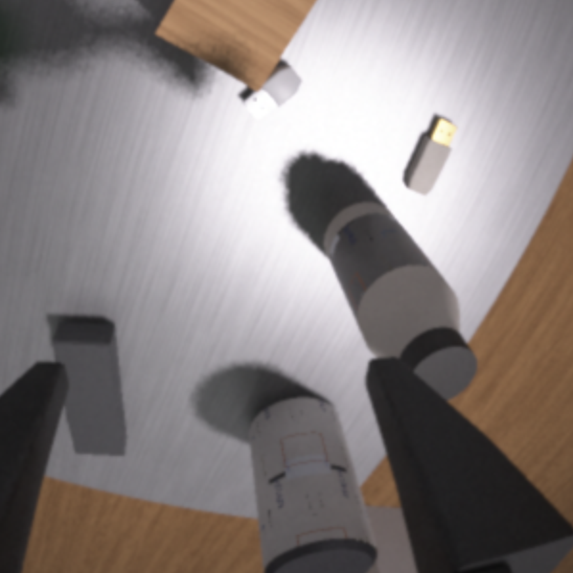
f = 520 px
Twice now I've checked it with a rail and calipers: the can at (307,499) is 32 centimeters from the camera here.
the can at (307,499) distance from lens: 32 centimeters
